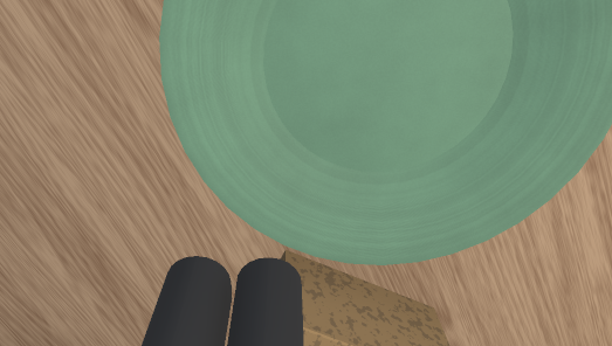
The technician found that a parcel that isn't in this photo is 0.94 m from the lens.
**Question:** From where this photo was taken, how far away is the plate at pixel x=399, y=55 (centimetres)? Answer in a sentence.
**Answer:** The camera is separated from the plate at pixel x=399, y=55 by 21.5 centimeters.

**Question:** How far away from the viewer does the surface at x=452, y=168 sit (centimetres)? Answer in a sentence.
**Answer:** The surface at x=452, y=168 is at a depth of 23.7 centimeters.

